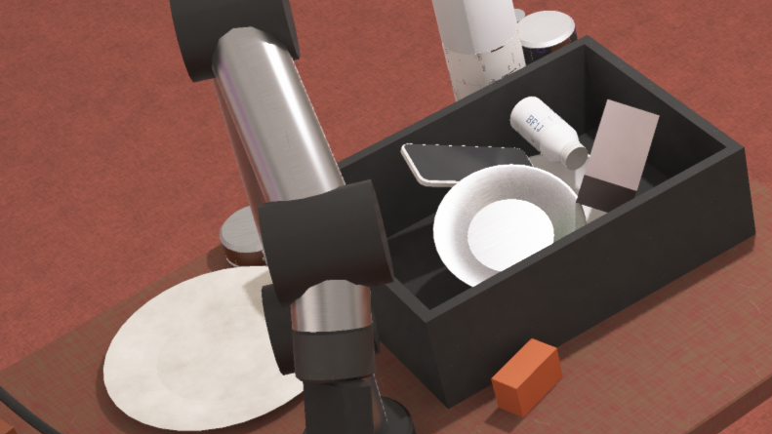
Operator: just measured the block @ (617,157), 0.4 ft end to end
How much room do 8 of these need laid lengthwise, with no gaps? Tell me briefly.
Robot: That comes to 3.2 ft.
